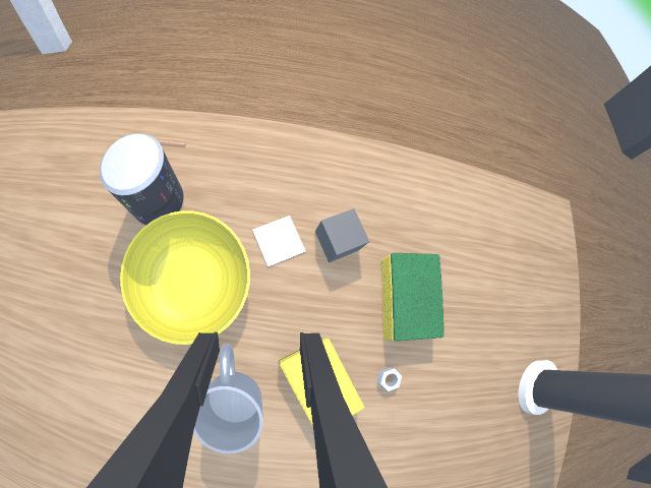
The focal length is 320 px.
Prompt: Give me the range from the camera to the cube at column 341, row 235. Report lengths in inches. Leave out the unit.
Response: 14.6

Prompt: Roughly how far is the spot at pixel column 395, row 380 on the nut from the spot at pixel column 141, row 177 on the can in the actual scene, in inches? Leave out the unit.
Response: 14.6

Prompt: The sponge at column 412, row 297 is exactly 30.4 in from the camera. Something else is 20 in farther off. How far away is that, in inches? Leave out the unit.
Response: 50.4

